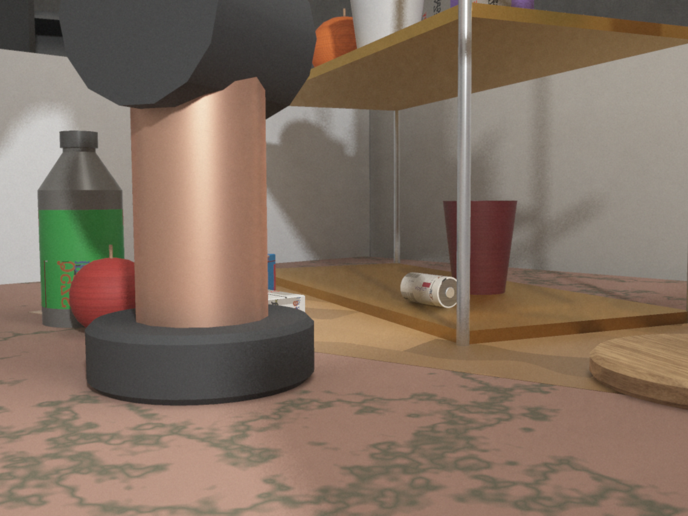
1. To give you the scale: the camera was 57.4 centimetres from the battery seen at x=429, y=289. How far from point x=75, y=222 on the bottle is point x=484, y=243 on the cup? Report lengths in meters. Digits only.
0.327
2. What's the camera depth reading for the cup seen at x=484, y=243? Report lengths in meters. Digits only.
0.641
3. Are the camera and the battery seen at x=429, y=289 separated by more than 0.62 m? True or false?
false
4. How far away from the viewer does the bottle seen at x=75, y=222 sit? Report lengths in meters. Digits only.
0.54
